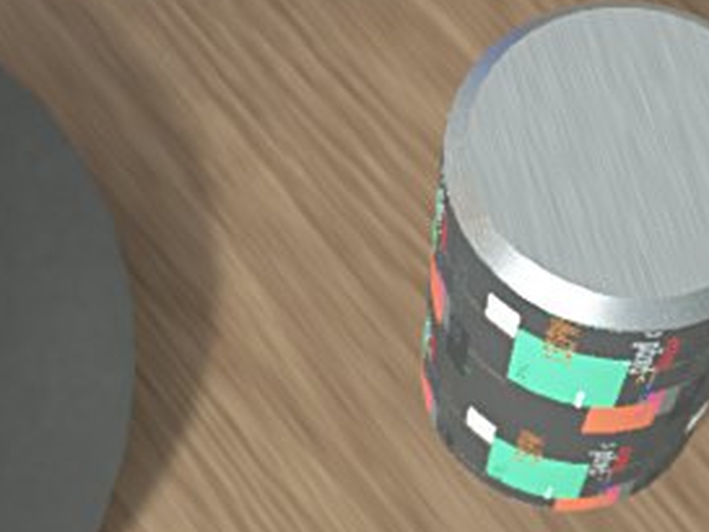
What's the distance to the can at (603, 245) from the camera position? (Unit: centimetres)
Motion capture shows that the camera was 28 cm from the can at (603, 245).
28 centimetres
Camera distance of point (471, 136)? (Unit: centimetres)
about 28.7 centimetres
